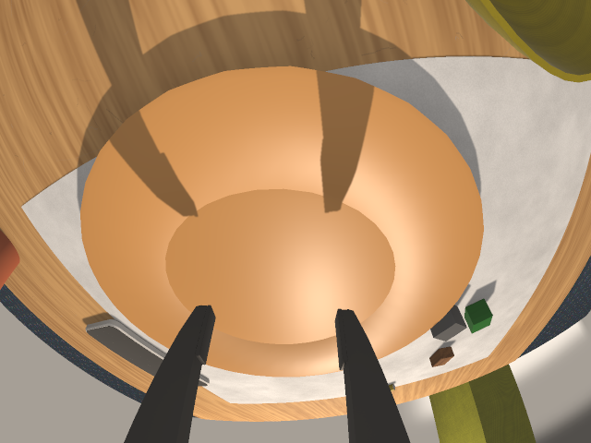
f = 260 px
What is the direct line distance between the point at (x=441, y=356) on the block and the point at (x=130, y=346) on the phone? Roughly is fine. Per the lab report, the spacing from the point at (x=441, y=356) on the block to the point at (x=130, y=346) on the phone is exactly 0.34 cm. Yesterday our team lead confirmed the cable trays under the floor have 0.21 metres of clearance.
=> That 0.34 cm doesn't fit this picture. I'd estimate 0.34 metres.
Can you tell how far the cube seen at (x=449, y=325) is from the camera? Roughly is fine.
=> 0.17 metres.
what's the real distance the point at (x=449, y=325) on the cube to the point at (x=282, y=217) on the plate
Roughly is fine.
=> 0.16 metres.
